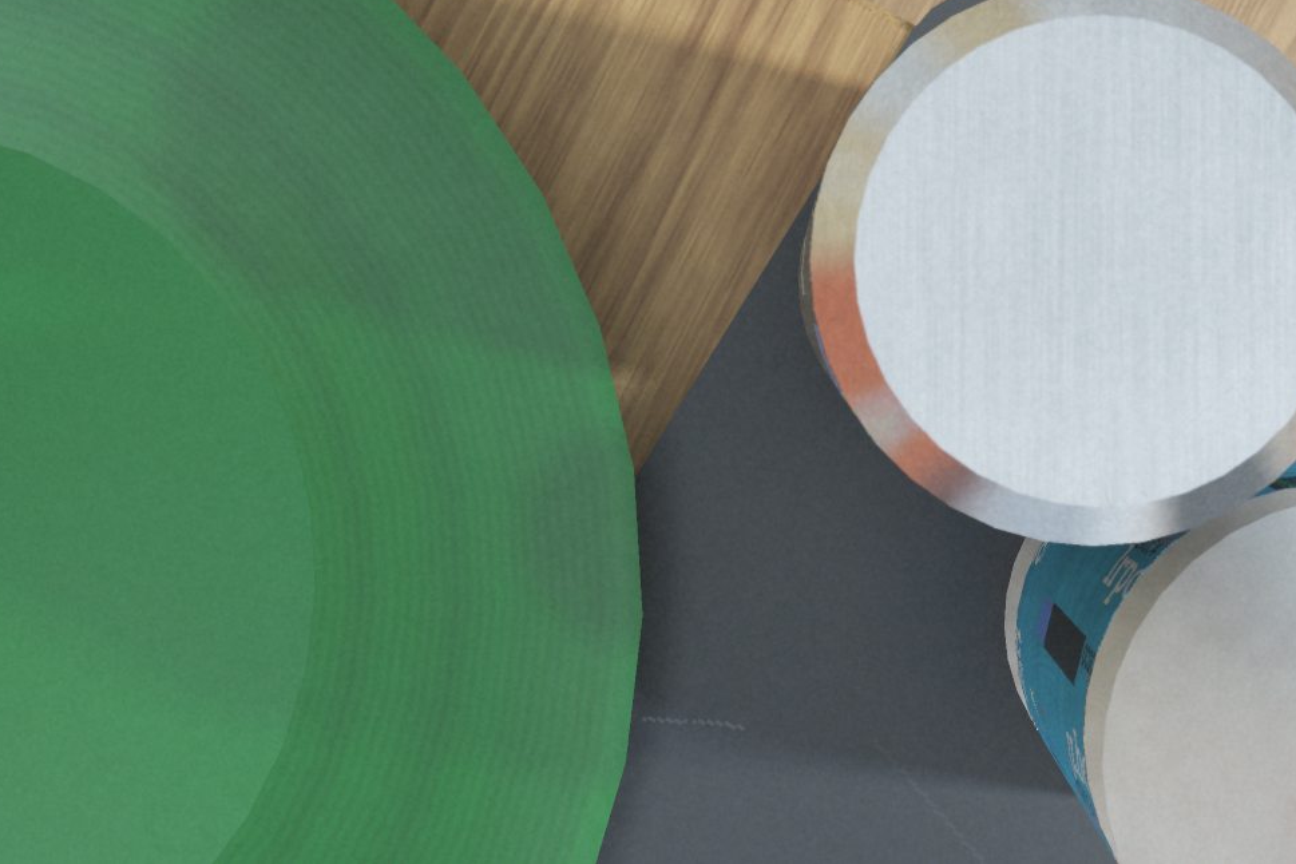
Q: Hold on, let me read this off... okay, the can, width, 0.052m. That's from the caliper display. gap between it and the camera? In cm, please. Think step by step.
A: True size = 5.2 cm (as stated)
Endpoints: (893, 63), (1292, 462)
Size in the image = sqrt((1292 - 893)**2 + (462 - 63)**2) = 564 px
Focal length ~ 1860 px
Depth = focal length * true size / size in the image = 1860 * 5.2 / 564 = 17.1 cm
